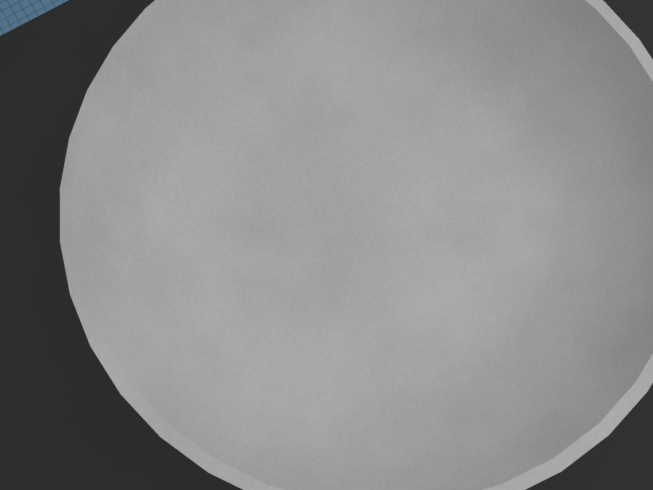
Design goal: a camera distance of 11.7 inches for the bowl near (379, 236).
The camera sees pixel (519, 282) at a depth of 8.3 inches.
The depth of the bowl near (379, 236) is 8.5 inches.
